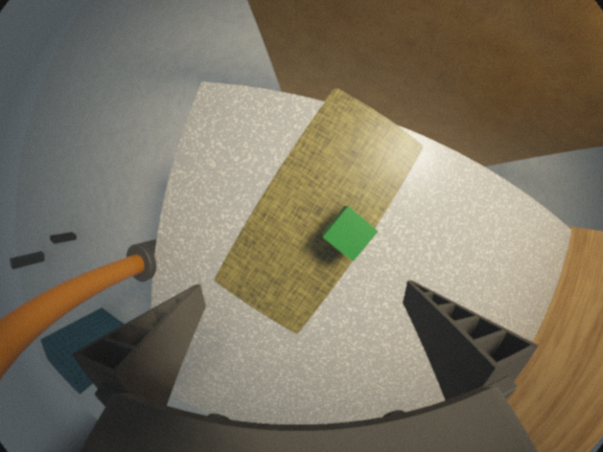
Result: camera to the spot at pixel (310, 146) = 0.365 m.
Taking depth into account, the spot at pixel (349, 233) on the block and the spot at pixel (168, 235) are 0.339 m apart.
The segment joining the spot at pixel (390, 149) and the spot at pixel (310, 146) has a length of 0.137 m.
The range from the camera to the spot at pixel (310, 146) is 0.365 m.
